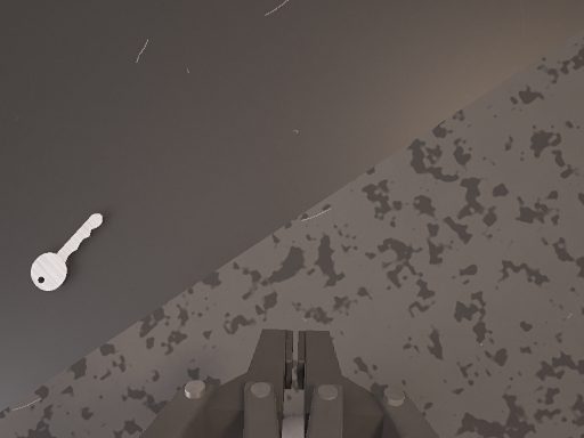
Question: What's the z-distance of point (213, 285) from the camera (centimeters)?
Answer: 24.1 cm

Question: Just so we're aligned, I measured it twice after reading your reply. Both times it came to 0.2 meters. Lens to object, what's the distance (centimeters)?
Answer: 20 cm

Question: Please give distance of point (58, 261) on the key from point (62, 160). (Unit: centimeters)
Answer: 5 cm

